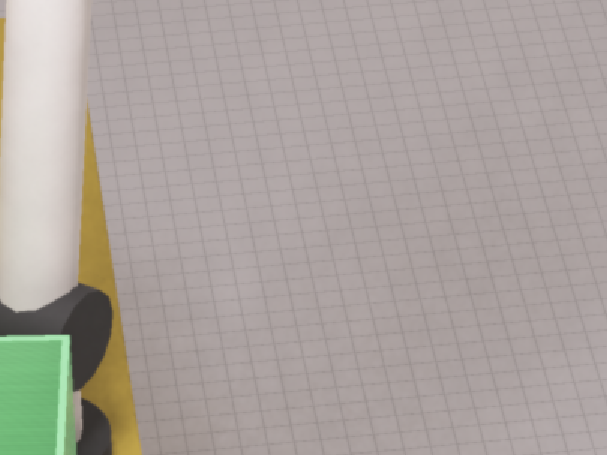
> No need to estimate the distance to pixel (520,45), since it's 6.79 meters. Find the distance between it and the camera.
Pixel (520,45) is at a depth of 6.79 meters.
